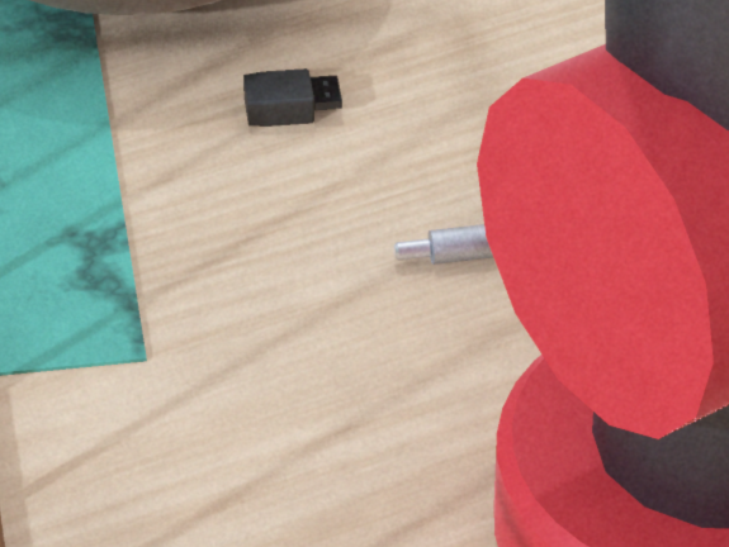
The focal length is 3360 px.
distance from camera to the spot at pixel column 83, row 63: 1070 millimetres
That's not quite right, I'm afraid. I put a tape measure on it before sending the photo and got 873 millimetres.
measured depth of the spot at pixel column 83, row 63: 873 millimetres
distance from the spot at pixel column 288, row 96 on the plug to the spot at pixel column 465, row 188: 53 millimetres
